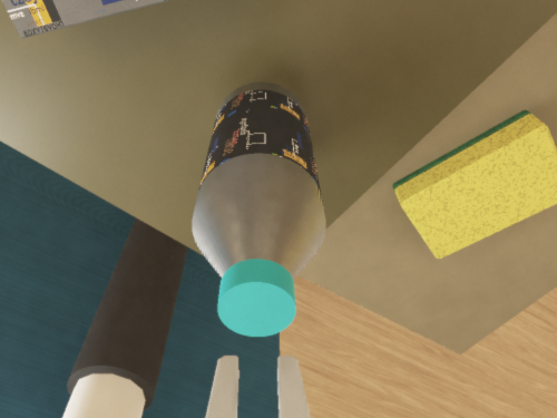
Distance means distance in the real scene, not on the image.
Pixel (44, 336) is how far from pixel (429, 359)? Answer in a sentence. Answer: They're about 1.486 metres apart.
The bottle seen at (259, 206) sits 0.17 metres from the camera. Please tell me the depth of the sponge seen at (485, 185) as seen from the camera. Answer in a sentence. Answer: The depth is 0.283 metres.
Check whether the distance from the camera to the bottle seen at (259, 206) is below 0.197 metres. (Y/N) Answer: Y
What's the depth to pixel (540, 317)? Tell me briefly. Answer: 1.437 metres from the camera.
